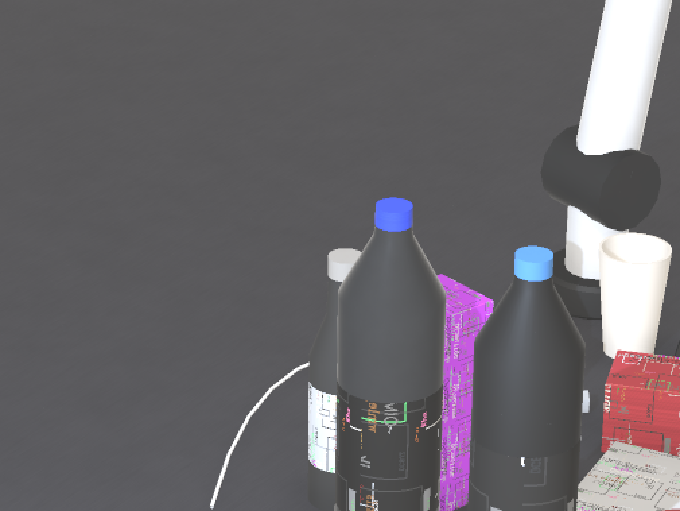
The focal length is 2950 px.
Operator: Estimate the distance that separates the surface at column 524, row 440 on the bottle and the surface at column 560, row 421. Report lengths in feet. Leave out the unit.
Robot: 0.1
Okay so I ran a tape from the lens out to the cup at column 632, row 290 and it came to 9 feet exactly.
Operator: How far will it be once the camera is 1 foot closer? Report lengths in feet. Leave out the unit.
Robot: 8
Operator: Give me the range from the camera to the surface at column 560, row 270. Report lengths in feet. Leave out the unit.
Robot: 9.5
